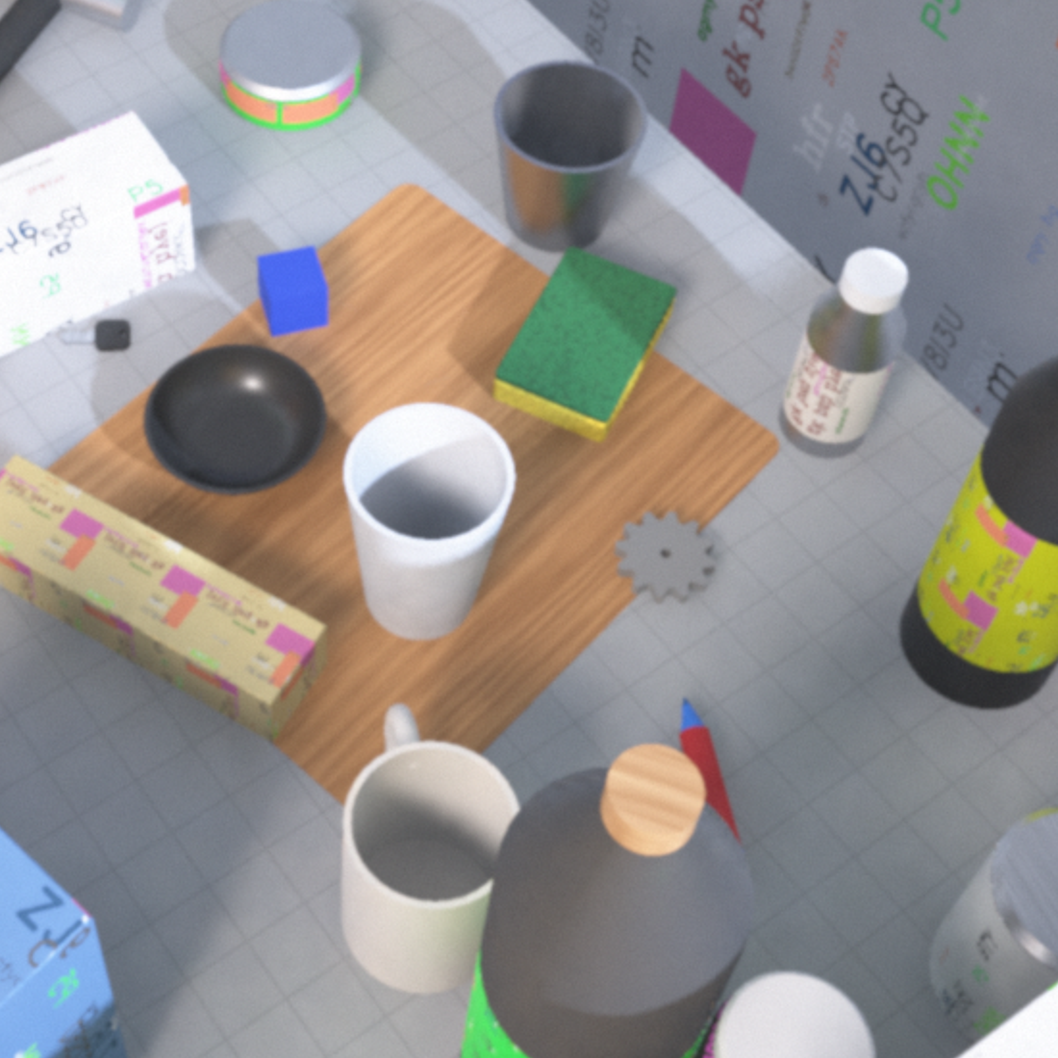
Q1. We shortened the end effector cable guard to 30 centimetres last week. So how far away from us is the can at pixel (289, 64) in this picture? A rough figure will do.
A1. 118 centimetres

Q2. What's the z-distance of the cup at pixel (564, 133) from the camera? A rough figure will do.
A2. 115 centimetres

